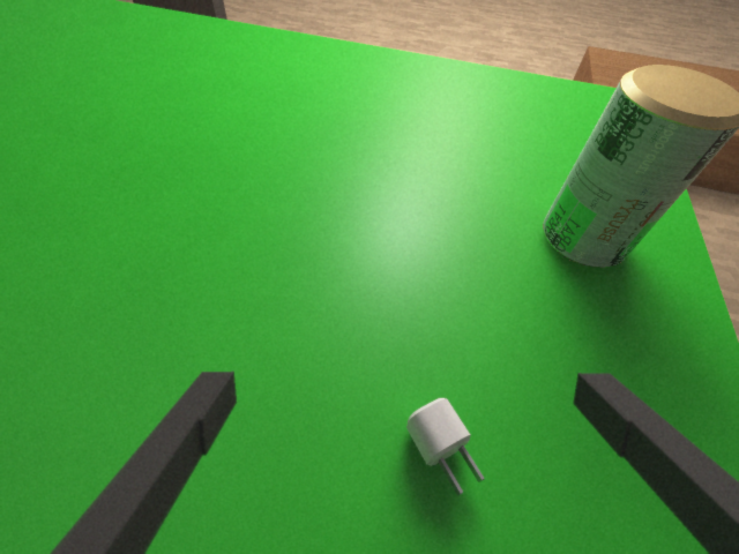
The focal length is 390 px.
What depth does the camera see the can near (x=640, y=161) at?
8.9 inches.
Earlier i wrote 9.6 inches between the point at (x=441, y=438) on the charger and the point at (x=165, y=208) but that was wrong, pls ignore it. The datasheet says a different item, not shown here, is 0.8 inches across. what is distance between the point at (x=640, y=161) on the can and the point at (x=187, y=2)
92.7 inches.
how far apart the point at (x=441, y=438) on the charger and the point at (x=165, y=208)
10.6 inches.
